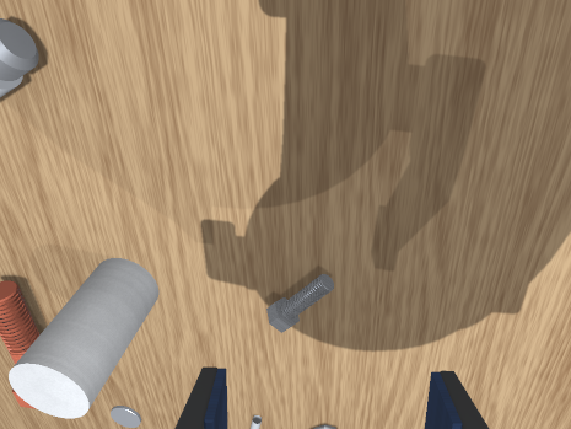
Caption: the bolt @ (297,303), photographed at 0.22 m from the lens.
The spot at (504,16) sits 0.15 m from the camera.
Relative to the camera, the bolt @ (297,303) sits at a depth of 0.22 m.
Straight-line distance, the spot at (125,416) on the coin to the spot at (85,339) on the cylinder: 0.14 m.
